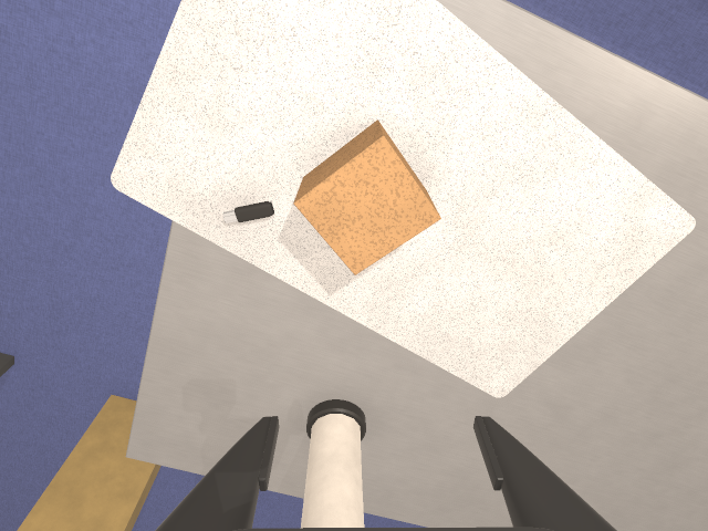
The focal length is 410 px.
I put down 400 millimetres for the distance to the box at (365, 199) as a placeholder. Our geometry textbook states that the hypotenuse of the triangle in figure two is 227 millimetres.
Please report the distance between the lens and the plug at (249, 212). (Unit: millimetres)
467 millimetres
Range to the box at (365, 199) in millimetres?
378 millimetres
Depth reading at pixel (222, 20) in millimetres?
390 millimetres
